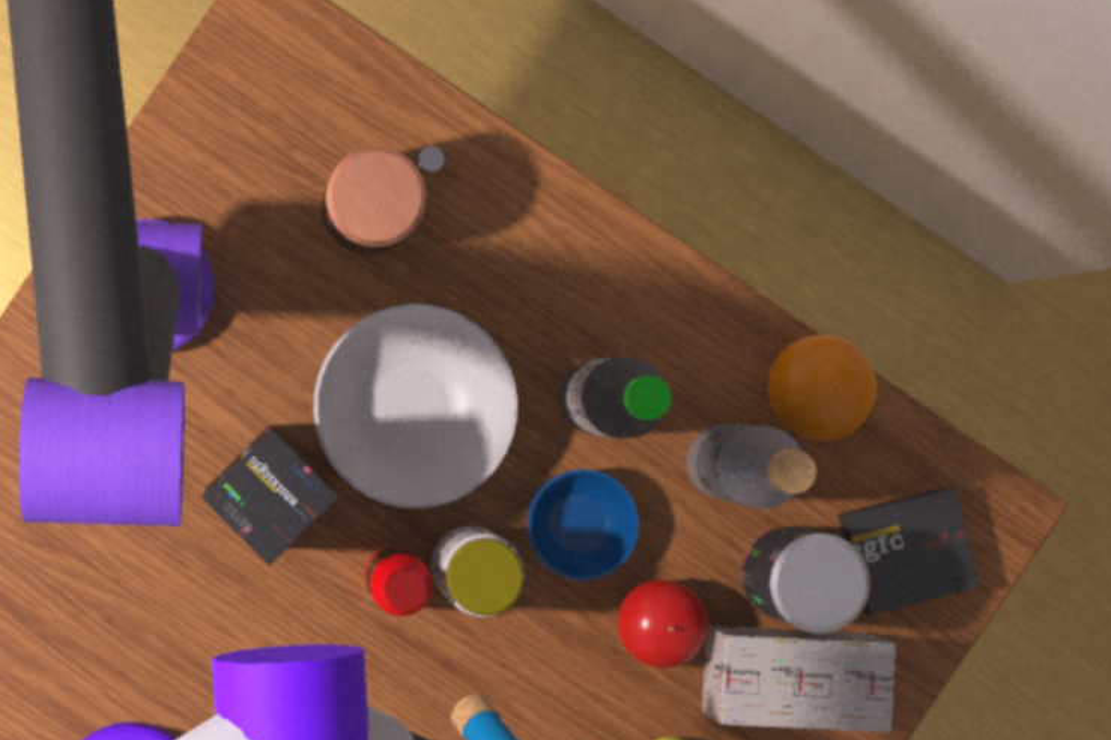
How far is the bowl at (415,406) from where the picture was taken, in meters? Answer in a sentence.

The camera sees the bowl at (415,406) at a depth of 1.82 m.

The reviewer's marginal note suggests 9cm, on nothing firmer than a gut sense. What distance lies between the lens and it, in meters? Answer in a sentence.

Relative to the camera, the bowl at (415,406) sits at a depth of 1.82 m.

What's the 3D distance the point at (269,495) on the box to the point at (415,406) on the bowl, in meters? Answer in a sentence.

Measured point to point, the point at (269,495) on the box and the point at (415,406) on the bowl are 0.23 m apart.

